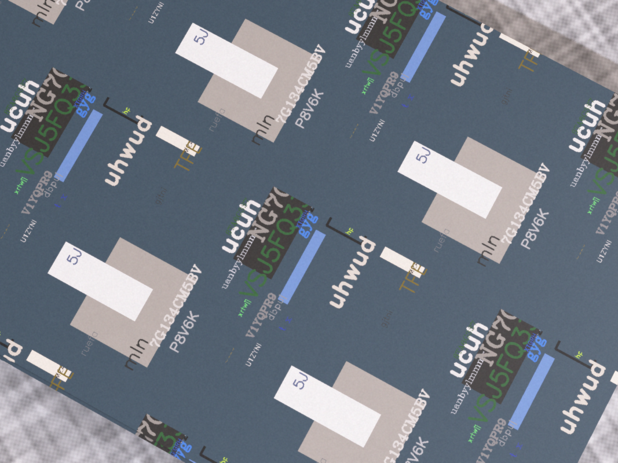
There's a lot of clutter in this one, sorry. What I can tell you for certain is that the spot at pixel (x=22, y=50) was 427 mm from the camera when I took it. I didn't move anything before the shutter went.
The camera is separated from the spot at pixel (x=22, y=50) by 427 mm.
